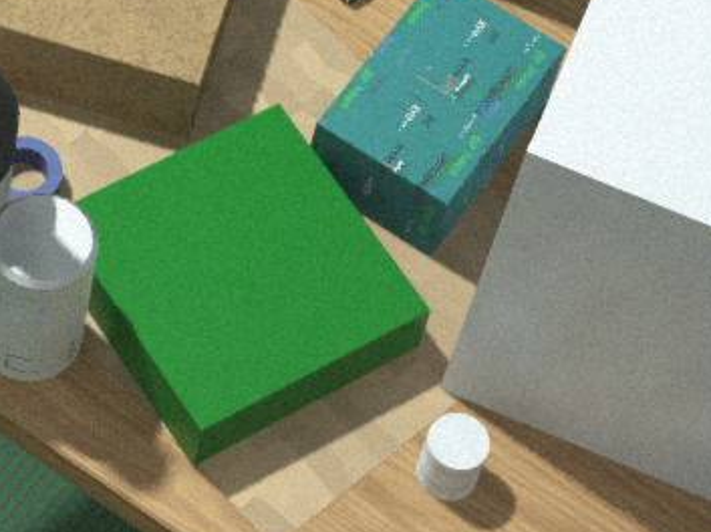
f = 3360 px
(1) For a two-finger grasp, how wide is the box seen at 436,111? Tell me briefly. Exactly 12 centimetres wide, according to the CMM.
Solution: According to the information above, 12 centimetres.
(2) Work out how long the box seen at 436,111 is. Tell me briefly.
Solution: 18 centimetres.
